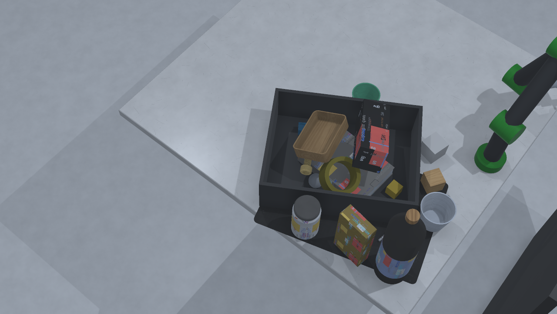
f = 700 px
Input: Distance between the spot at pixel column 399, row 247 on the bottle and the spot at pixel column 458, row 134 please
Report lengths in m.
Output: Approximately 0.55 m.
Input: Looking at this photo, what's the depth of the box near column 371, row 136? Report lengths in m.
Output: Approximately 1.76 m.
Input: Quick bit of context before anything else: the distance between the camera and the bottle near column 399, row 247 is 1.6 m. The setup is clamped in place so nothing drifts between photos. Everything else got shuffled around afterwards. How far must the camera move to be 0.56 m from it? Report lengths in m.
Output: 1.04 m.
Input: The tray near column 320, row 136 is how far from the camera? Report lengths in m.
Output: Approximately 1.92 m.
